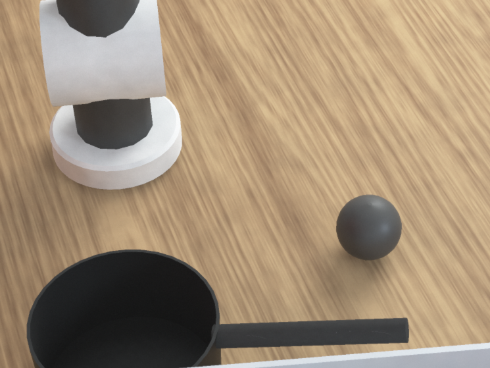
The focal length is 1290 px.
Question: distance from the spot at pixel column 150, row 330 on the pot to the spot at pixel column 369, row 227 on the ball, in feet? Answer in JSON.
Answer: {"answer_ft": 0.8}

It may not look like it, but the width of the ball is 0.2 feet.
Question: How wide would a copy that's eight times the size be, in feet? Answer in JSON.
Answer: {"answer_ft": 1.6}

